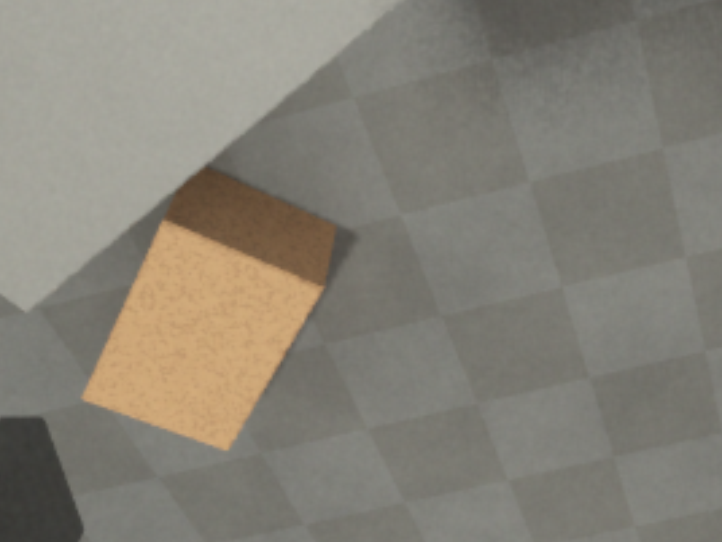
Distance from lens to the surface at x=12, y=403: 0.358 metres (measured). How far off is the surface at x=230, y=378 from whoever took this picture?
0.299 metres
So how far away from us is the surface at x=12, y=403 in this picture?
0.358 metres
